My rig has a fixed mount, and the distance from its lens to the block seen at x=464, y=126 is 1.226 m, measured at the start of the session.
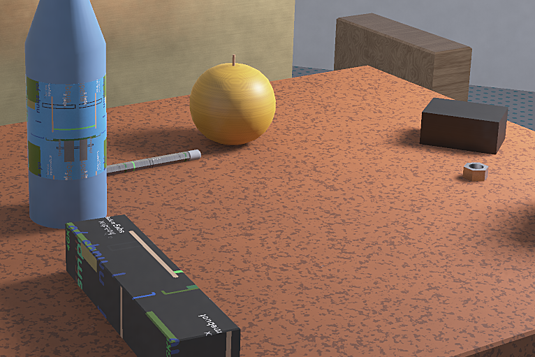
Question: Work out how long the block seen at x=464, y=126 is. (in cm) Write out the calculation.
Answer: Depth = 122.6 cm (your figure)
Opposite edges: (421, 120), (505, 131)
Apparent size = sqrt((505 - 421)**2 + (131 - 120)**2) = 85 px
Focal length ~ 1350 px
Real size = depth * apparent size / focal length = 122.6 * 85 / 1350 = 7.7 cm
